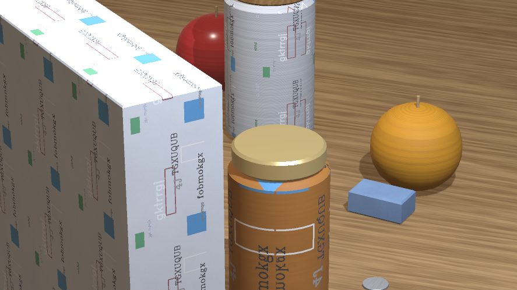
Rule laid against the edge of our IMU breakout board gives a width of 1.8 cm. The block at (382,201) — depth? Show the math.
Physical size: about 3.1 cm
Endpoints: (377, 218), (385, 183)
Apparent size = sqrt((385 - 377)^2 + (218 - 183)^2) = 36 px
Focal length: about 1700 px
Depth = focal length * physical size / apparent size = 1700 * 3.1 / 36 = 146.4 cm
